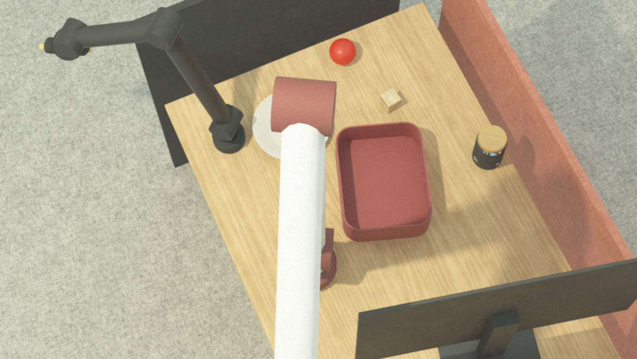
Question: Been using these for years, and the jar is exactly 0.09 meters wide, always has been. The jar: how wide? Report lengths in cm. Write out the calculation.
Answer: True size = 9.0 cm (given)
No estimate is needed, so the answer is 9.0 cm.
